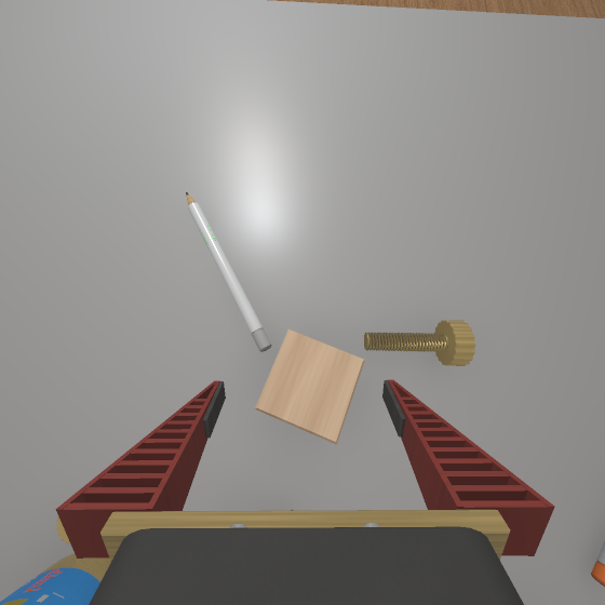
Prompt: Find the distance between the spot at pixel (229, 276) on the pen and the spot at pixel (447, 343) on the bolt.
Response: 0.149 meters.

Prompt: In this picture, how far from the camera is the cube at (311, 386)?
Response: 0.145 meters.

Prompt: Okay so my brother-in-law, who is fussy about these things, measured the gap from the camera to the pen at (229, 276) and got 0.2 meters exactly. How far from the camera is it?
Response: 0.2 meters.

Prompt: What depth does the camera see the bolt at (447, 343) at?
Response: 0.177 meters.

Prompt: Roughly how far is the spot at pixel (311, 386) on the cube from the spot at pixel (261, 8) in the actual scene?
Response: 0.381 meters.

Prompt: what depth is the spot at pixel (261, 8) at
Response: 0.295 meters.

